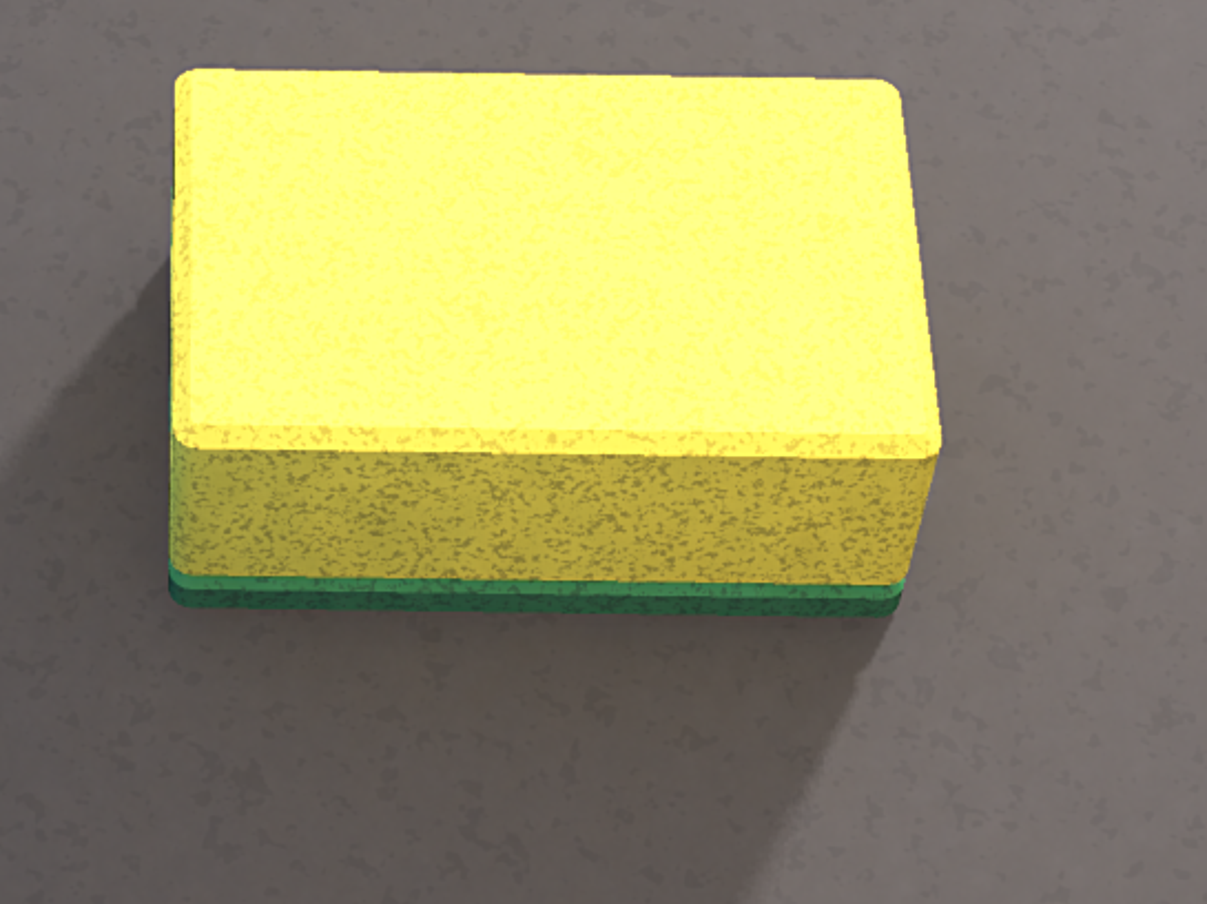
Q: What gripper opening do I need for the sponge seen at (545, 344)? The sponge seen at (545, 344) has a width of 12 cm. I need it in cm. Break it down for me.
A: Physical size = 12.0 cm, as given
No estimate is needed, so the answer is 12.0 cm.
